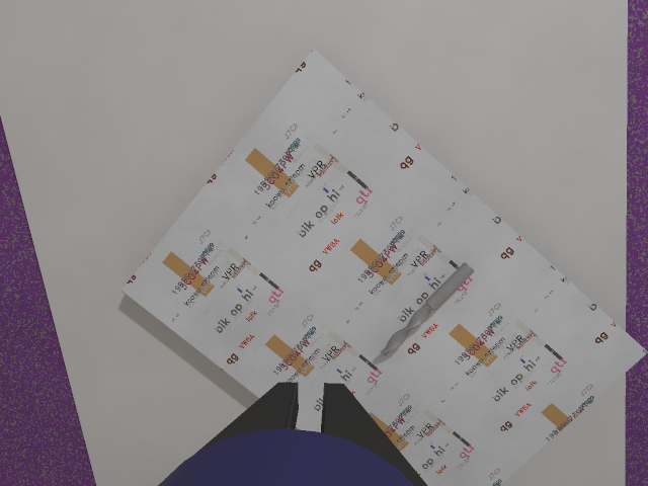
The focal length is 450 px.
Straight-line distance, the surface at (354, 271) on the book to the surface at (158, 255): 10.1 cm.
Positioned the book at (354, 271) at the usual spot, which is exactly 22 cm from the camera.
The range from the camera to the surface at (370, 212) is 21.4 cm.
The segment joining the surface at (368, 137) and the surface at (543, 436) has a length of 18.1 cm.
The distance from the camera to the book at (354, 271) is 22 cm.
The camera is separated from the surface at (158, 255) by 22.1 cm.
